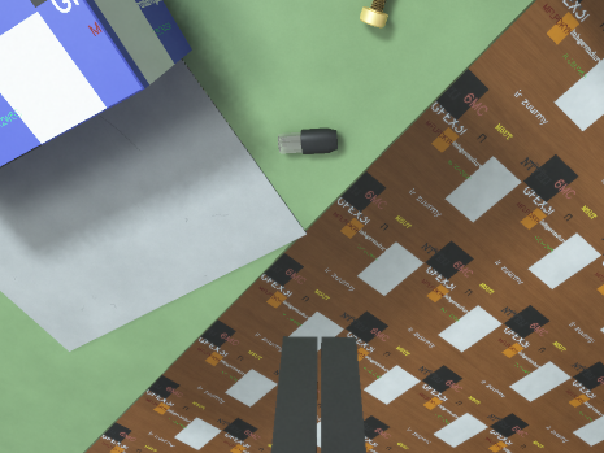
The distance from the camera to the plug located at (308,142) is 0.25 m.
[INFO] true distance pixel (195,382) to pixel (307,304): 0.35 m
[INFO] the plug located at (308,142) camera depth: 0.25 m
